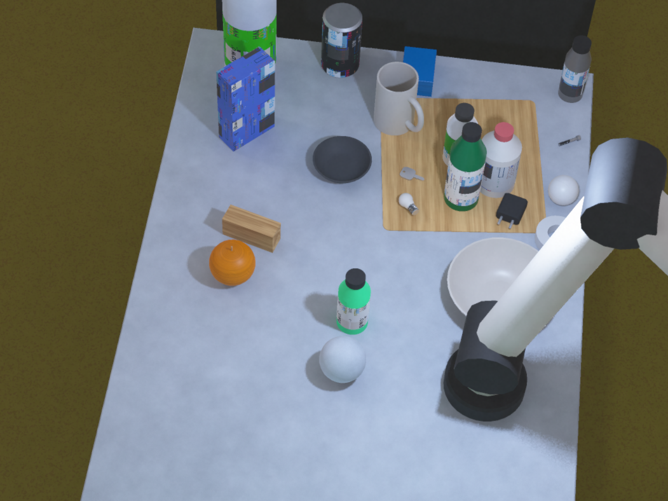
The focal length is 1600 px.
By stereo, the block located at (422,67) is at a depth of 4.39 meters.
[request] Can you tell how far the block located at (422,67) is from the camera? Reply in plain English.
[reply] From what you told me, 4.39 meters.
